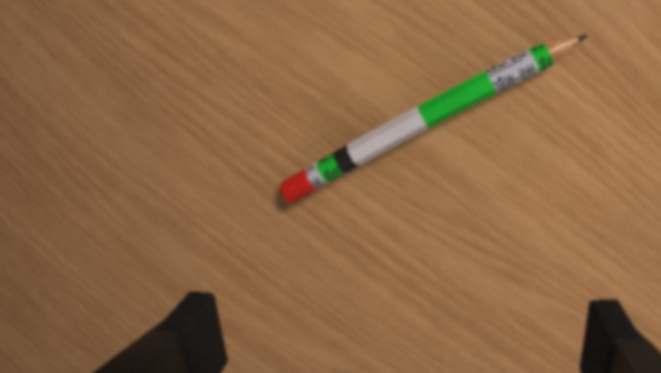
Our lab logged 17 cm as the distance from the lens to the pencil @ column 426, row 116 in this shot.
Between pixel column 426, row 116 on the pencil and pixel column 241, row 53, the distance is 7 cm.
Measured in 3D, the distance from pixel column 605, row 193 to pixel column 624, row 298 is 5 cm.
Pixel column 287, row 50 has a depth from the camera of 18 cm.
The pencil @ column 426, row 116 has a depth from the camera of 17 cm.
